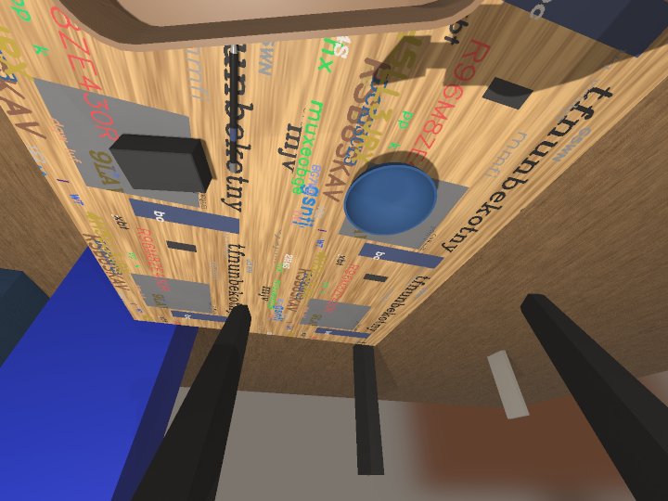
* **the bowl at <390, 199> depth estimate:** 372 mm
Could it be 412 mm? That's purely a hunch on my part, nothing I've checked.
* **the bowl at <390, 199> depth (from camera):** 372 mm
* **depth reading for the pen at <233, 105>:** 276 mm
